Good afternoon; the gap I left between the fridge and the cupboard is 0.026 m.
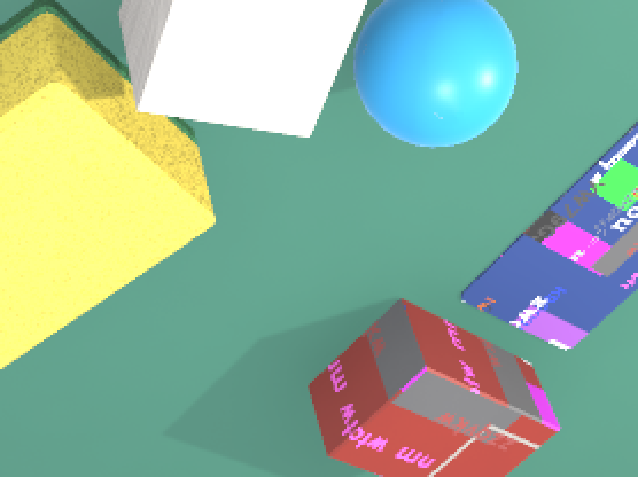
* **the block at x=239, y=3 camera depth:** 0.265 m.
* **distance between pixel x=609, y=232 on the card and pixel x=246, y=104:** 0.156 m.
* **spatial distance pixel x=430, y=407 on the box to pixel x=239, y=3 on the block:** 0.162 m.
